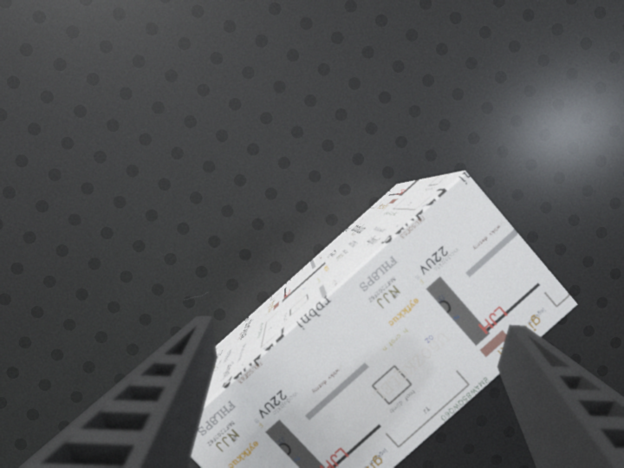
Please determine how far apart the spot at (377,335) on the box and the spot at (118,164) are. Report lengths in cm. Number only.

15

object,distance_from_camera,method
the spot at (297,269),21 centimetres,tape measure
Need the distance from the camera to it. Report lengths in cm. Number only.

21

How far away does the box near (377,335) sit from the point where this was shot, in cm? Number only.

12.8

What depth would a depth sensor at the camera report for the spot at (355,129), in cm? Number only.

20.7

